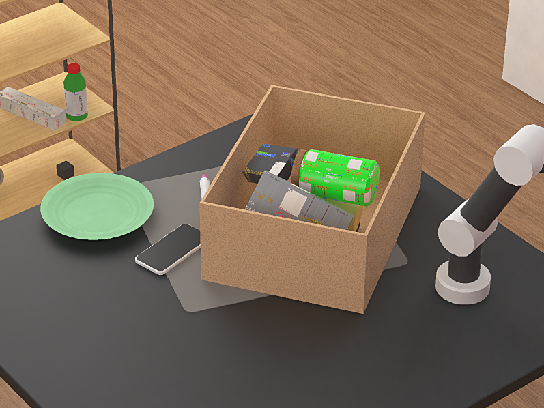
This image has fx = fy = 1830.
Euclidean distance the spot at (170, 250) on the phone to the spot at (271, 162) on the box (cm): 24
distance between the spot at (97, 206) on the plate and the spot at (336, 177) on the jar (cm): 50
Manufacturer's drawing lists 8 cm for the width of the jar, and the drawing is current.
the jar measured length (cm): 15
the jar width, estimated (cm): 8
